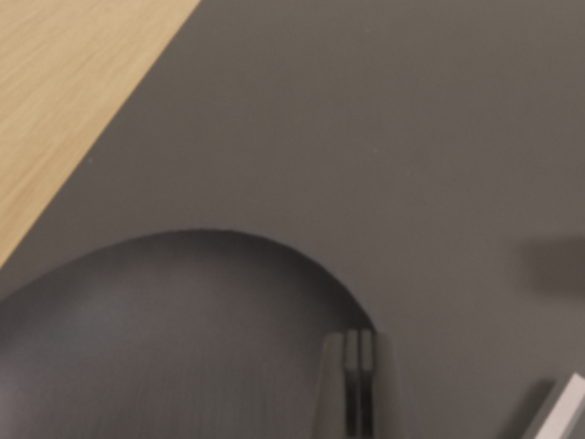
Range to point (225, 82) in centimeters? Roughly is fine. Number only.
28
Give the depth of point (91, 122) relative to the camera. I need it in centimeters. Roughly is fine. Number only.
197
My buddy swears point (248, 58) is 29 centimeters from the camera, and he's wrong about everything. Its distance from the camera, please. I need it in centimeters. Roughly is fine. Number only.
31
